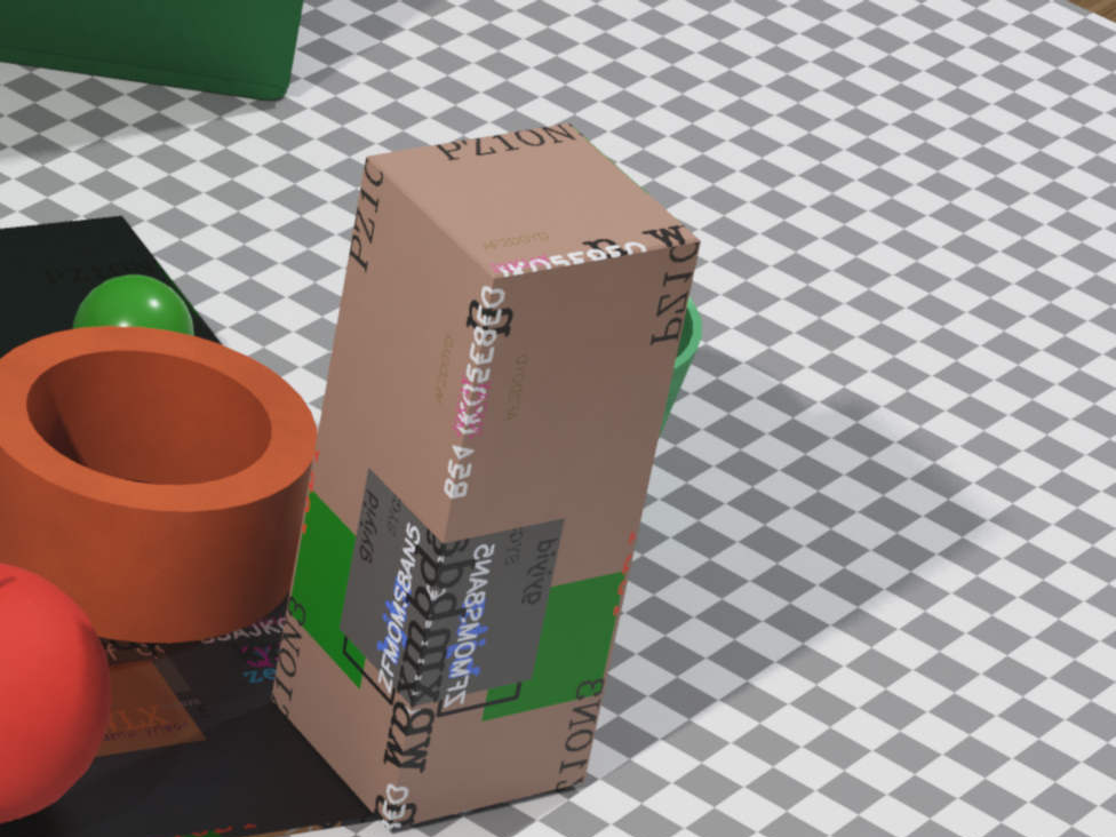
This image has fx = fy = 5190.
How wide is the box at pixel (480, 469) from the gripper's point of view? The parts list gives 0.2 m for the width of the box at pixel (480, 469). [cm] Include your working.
True size ≈ 20.0 cm, as given
Answer: 20.0 cm
